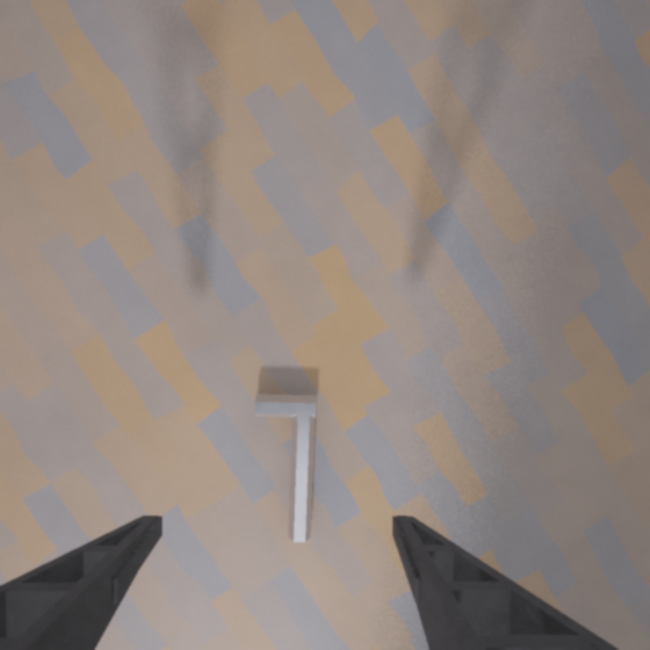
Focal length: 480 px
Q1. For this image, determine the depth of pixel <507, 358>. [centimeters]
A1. 18.3 cm from the camera.

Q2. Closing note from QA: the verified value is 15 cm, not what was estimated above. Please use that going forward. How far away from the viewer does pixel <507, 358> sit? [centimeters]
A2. The camera is 15 cm from pixel <507, 358>.

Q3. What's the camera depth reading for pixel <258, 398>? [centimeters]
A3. That's 14.2 cm.

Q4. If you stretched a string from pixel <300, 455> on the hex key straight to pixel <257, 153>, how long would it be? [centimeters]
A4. It comes to 9 cm.

